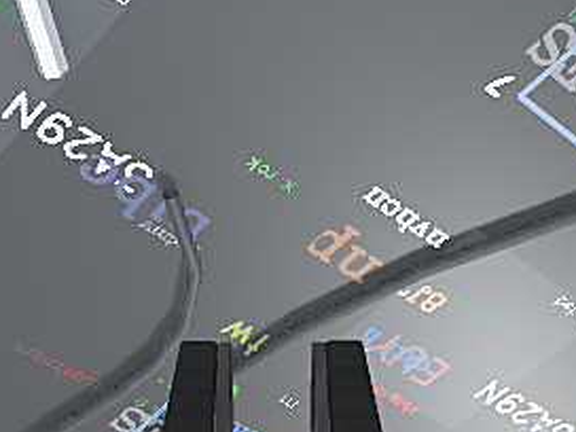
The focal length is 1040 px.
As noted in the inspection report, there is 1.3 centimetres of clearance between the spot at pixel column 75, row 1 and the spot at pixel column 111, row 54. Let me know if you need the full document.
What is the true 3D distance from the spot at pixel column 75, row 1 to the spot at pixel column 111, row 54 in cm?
1.3
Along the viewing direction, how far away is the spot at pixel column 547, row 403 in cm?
27.8
